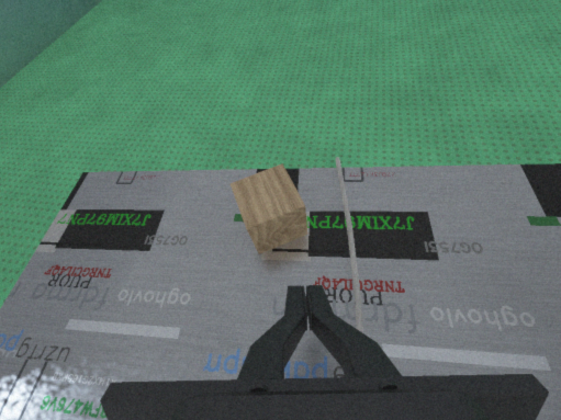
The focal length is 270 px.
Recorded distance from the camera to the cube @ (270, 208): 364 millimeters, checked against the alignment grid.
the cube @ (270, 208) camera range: 364 millimeters
